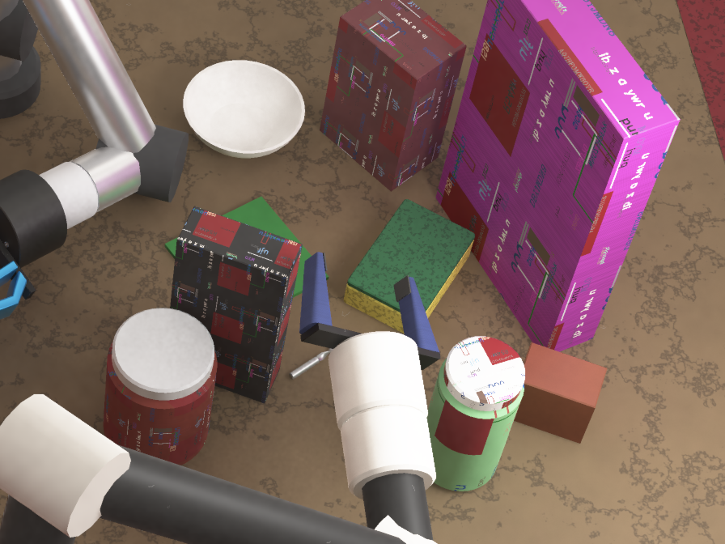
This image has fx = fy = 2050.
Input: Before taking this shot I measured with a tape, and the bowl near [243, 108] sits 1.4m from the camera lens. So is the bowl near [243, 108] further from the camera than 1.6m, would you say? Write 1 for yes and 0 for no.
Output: 0
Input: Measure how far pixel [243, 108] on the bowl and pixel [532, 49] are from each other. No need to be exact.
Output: 0.3m
